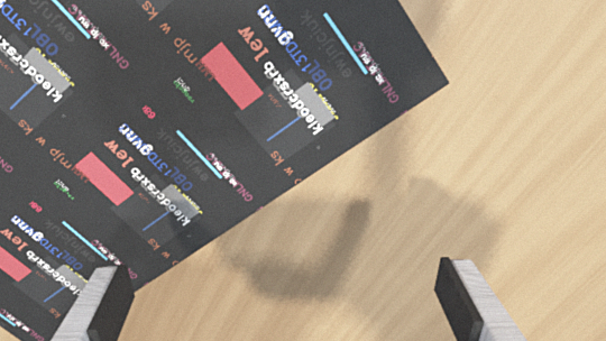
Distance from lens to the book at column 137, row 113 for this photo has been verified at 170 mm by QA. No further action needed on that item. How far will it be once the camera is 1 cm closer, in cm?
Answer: 16 cm
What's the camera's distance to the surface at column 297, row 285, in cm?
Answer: approx. 25.2 cm
